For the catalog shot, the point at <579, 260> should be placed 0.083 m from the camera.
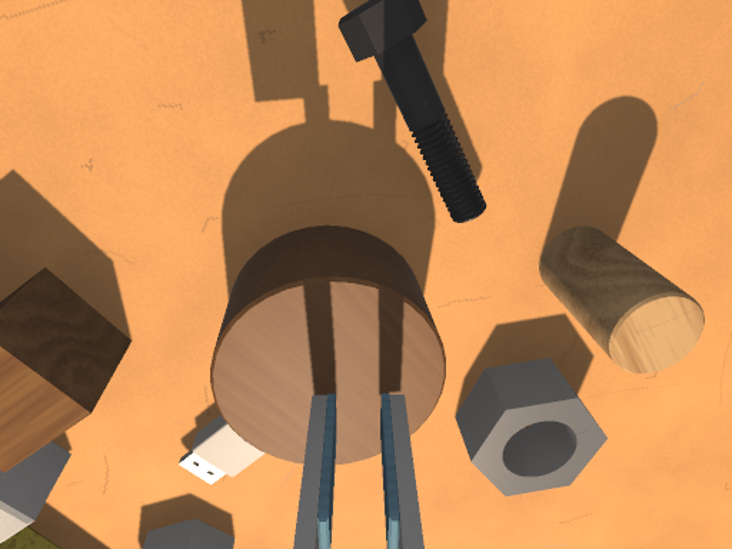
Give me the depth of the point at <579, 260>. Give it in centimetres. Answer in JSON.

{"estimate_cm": 13.2}

